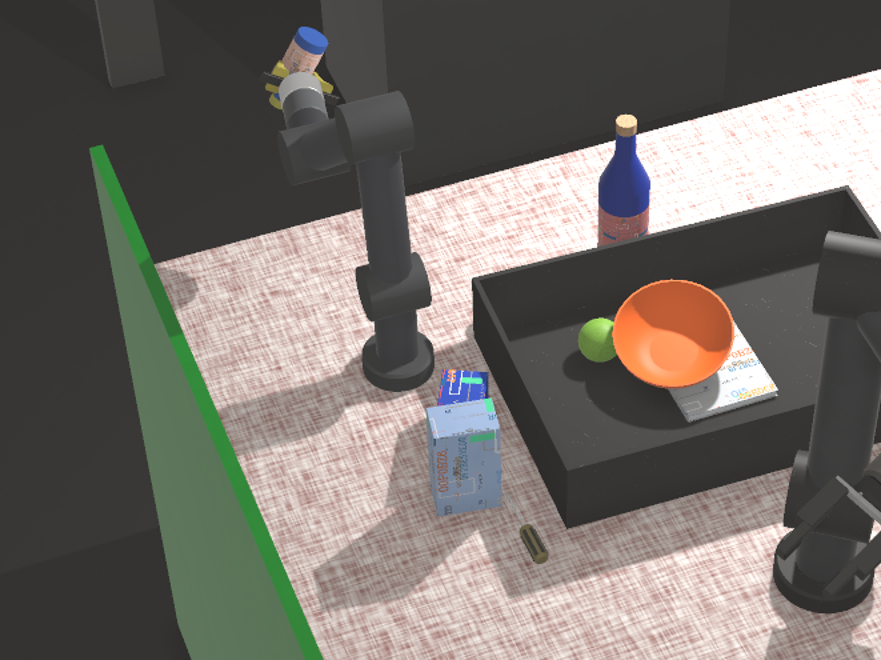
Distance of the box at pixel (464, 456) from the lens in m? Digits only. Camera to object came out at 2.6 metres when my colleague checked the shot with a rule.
2.6

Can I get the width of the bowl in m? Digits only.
0.14

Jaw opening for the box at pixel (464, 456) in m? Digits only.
0.08

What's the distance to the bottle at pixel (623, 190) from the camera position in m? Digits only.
2.81

